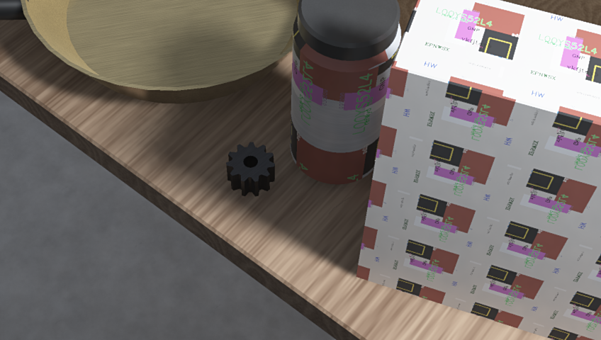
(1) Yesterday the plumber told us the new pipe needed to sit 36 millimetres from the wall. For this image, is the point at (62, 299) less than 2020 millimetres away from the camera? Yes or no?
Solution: Yes
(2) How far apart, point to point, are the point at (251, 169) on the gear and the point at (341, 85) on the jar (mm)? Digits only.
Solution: 111
